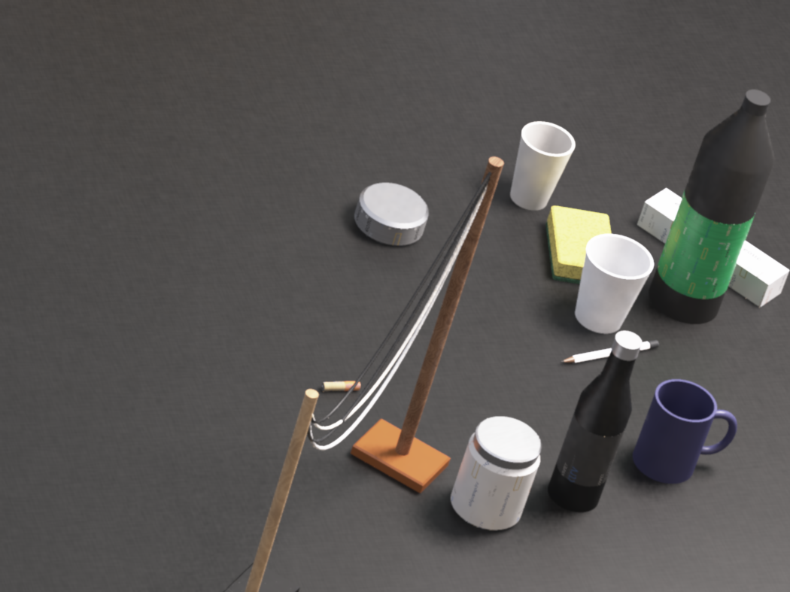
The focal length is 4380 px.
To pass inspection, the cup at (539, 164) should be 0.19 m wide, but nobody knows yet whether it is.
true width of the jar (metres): 0.08
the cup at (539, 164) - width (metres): 0.06
